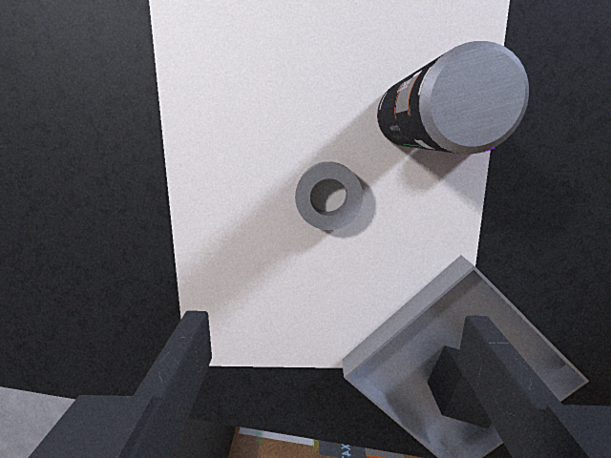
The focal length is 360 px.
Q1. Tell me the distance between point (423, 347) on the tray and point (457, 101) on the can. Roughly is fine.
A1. Taking depth into account, point (423, 347) on the tray and point (457, 101) on the can are 26cm apart.

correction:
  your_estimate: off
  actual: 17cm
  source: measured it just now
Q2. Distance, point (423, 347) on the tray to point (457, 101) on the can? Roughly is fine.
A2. Measured in 3D, the distance from point (423, 347) on the tray to point (457, 101) on the can is 17cm.

